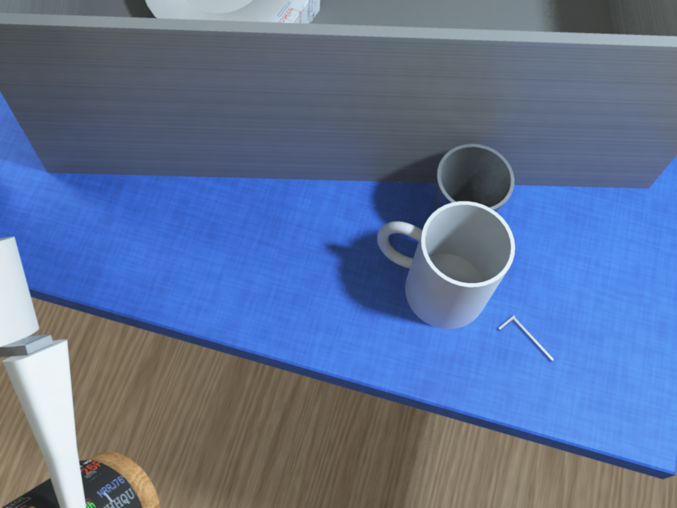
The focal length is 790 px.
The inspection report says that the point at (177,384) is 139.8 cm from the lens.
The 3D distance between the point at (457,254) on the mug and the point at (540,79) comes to 18.9 cm.
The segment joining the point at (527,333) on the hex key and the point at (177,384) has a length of 82.6 cm.
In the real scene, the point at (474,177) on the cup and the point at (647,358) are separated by 23.1 cm, point to point.
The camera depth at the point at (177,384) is 139.8 cm.
